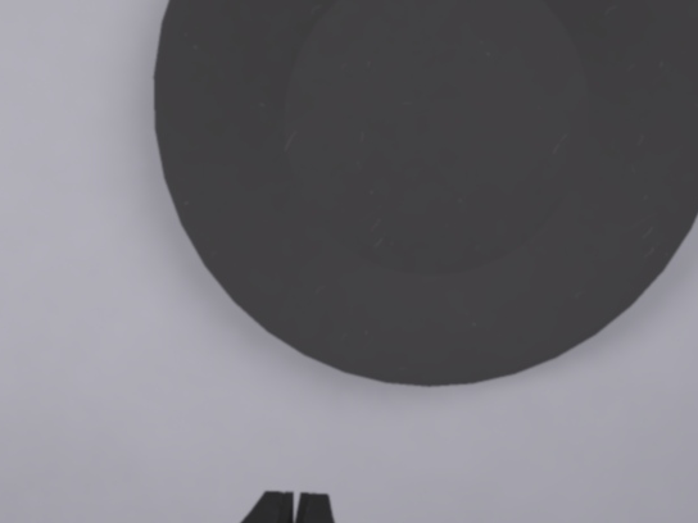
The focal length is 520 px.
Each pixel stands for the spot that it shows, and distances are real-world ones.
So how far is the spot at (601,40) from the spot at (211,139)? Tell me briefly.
Around 15 centimetres, point to point.
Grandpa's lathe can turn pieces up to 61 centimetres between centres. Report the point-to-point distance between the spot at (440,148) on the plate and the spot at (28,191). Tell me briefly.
17.1 centimetres or so.
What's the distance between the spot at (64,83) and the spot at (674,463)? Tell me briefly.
approx 31.8 centimetres
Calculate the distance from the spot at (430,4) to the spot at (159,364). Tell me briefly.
Somewhere around 19 centimetres.
